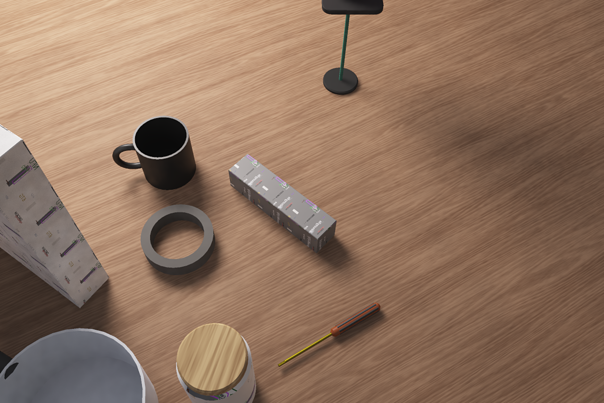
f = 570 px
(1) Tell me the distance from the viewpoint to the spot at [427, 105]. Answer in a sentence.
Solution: It's roughly 97.7 cm from the lens.
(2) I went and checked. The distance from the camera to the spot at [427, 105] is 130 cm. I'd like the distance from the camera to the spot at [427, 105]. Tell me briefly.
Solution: 130 cm from the camera.
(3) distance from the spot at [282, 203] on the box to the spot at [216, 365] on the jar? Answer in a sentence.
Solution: It comes to 37.7 cm.
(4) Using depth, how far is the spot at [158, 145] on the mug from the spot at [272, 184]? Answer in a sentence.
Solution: I get 27.2 cm.
